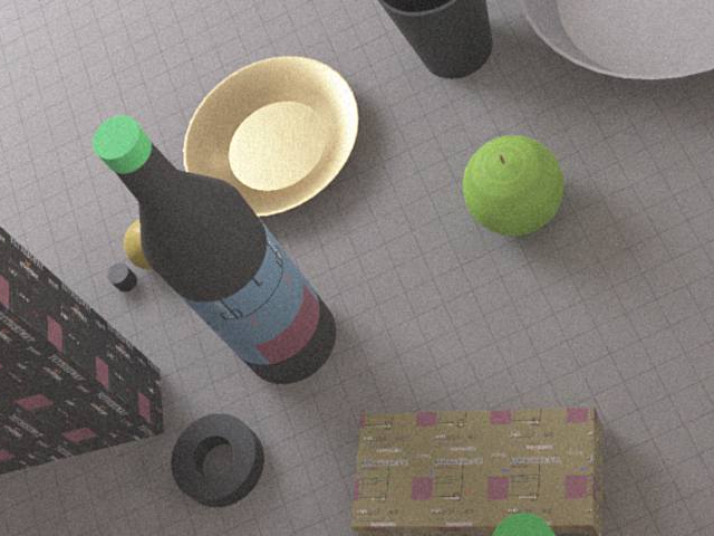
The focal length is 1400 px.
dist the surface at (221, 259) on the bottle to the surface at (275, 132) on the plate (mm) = 289
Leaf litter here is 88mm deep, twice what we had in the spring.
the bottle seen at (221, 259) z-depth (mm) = 904
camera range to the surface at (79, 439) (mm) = 1069
